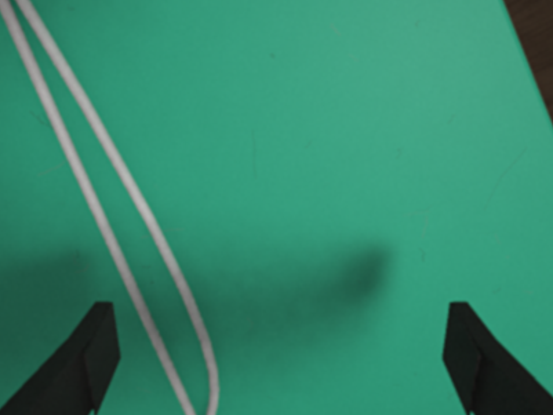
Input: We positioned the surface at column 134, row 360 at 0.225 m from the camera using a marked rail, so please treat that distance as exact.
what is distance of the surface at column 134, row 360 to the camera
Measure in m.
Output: 0.225
